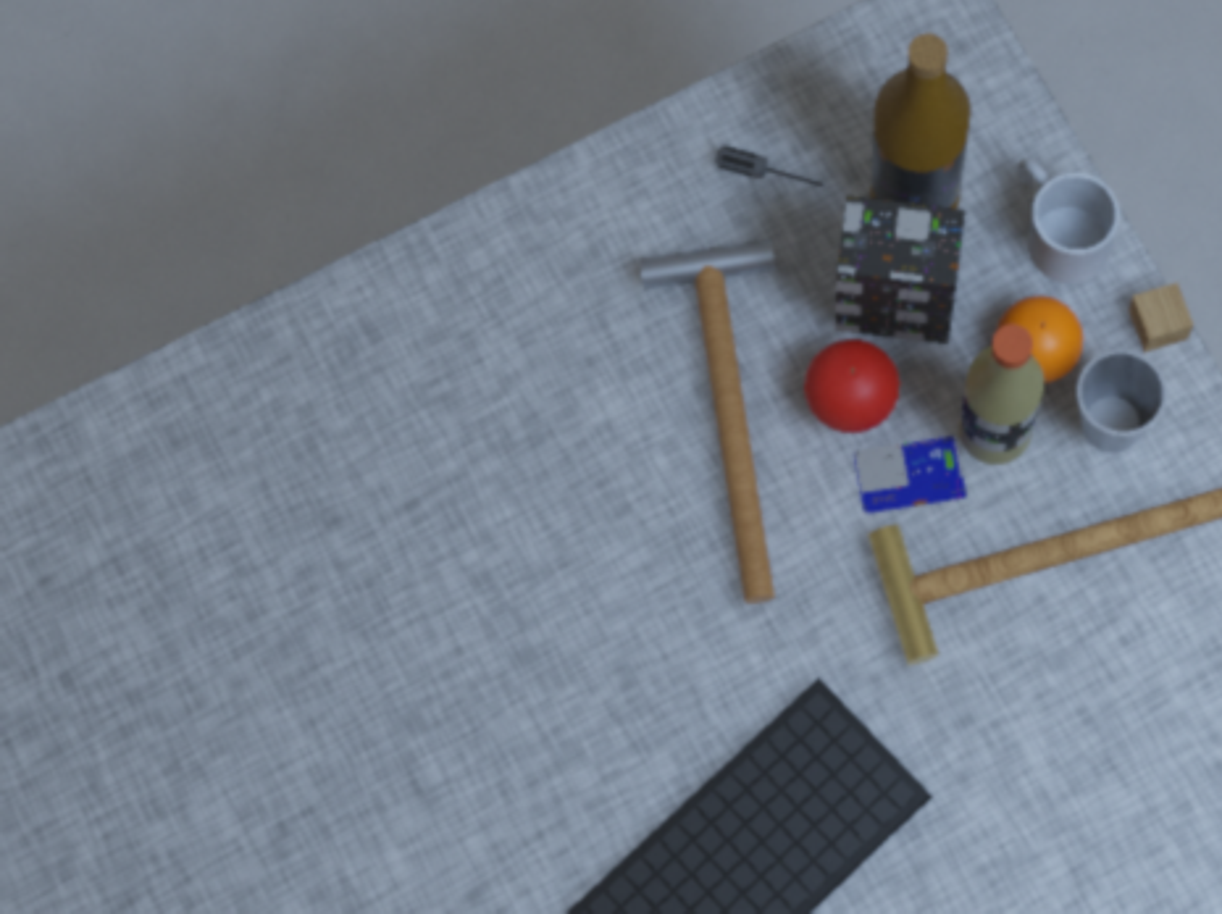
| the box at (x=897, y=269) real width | 9 cm |
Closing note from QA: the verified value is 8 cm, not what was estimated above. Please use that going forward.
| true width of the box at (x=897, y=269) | 8 cm |
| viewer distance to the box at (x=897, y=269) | 210 cm |
